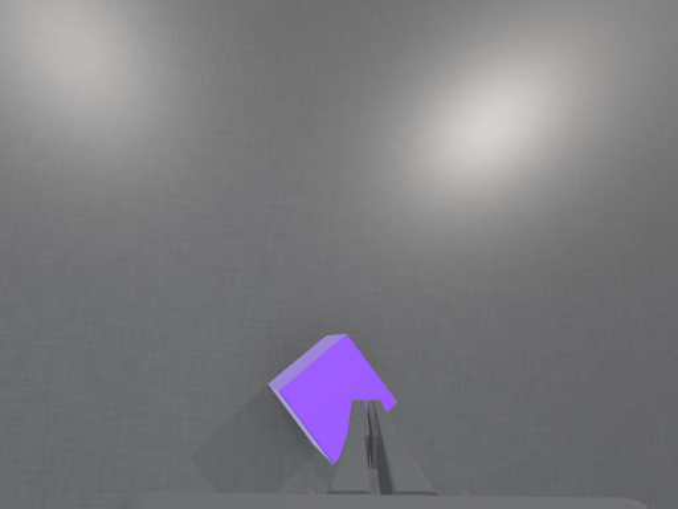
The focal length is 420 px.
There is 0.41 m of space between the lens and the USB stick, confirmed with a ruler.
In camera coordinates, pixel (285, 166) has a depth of 0.272 m.
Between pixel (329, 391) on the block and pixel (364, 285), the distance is 0.082 m.
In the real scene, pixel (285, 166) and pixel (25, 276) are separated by 0.154 m, point to point.
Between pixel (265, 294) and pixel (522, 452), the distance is 0.197 m.
